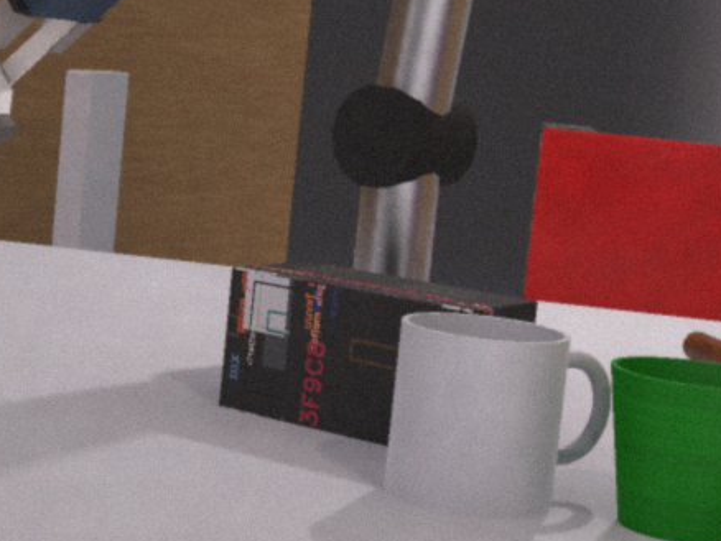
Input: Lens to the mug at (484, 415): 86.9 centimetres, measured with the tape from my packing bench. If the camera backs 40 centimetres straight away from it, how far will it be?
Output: 126.9 centimetres
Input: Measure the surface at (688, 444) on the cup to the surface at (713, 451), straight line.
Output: 1.2 centimetres
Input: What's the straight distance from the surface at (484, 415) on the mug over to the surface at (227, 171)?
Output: 526.3 centimetres
